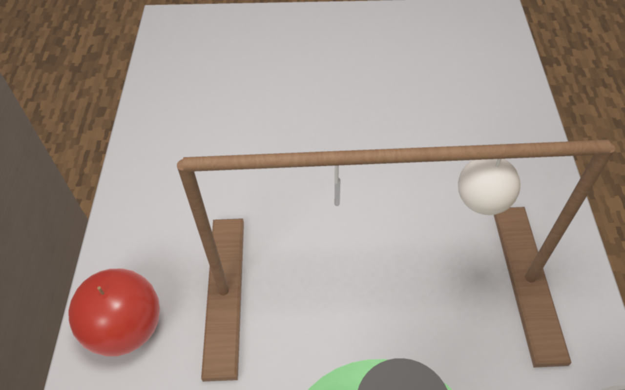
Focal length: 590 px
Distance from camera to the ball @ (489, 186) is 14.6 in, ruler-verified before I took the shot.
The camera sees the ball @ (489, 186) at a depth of 14.6 in.
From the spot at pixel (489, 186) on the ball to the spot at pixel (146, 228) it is 12.7 in.
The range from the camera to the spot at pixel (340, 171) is 23 in.
